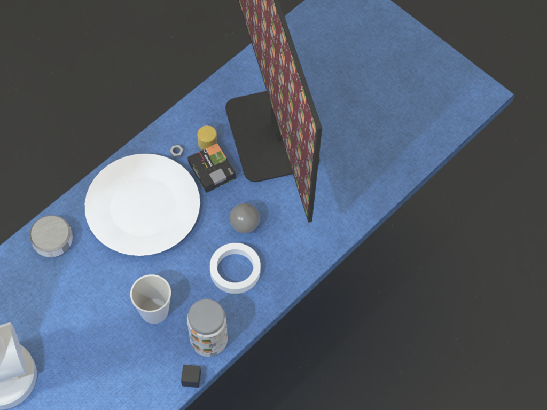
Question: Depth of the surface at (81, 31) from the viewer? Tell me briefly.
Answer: The camera is 3.2 metres from the surface at (81, 31).

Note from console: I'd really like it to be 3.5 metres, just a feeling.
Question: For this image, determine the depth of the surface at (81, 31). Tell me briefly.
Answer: The depth is 3.2 metres.

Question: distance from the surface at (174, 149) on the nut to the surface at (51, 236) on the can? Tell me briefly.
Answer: Around 0.3 metres.

